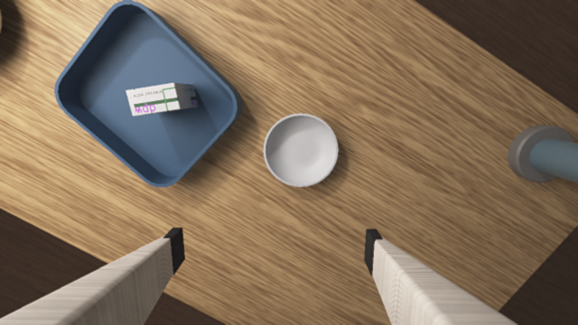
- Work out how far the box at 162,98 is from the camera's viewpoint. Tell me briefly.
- Maybe 15 inches.
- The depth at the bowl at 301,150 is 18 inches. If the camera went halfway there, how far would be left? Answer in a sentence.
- It works out to 9 inches.
